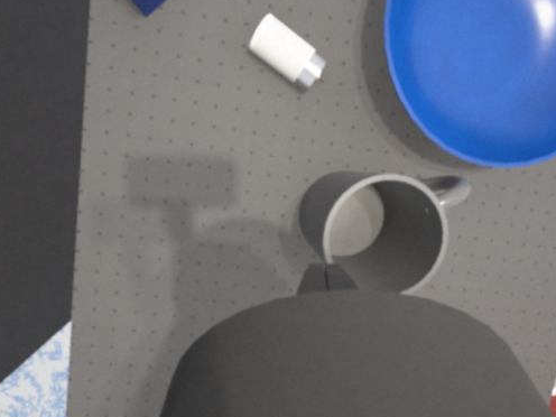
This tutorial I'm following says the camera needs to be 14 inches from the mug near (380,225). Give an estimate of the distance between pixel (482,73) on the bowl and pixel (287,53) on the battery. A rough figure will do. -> 6 inches.
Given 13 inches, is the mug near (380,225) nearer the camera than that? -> Yes.
